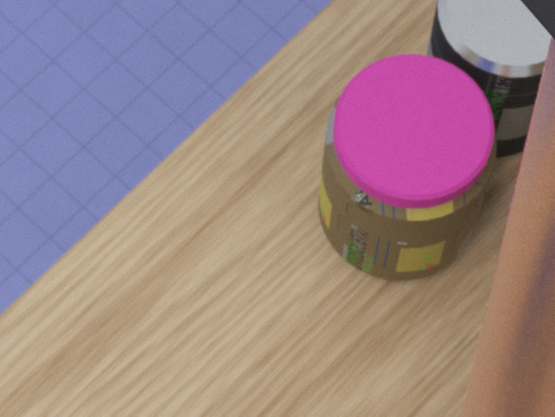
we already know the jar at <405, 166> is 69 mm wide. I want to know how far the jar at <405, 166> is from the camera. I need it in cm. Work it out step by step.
Actual size ≈ 6.9 cm (your figure)
Edge pixels: (322, 157), (489, 177)
Size in pixels = √((489 - 322)² + (177 - 157)²) = 168 px
Focal length ≈ 2080 px
Distance from the camera = focal length × actual size / size in pixels = 2080 × 6.9 / 168 = 85.4 cm
